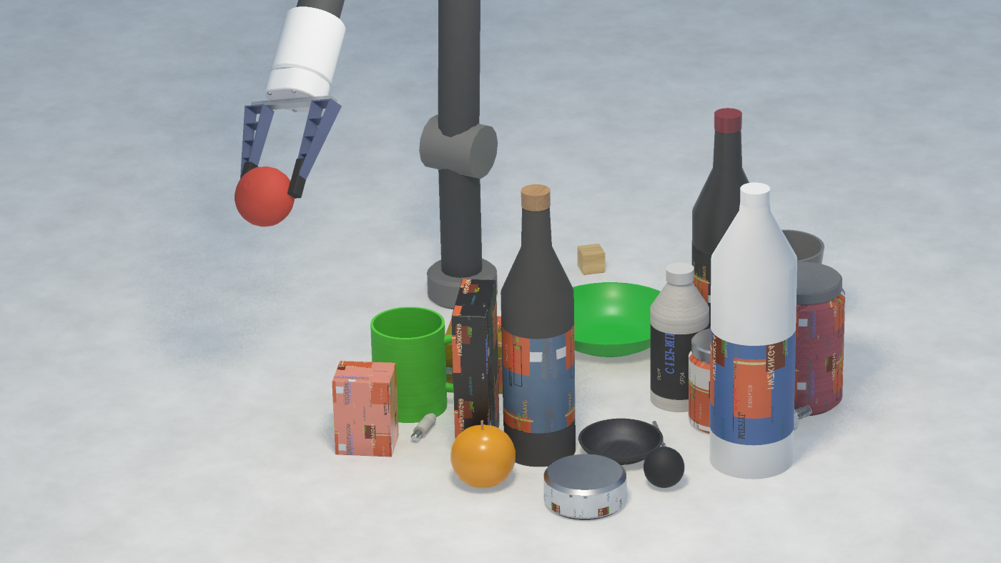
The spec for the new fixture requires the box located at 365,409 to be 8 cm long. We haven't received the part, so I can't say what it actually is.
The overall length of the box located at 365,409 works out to 10 cm.
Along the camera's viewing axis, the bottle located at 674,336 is 353 cm out.
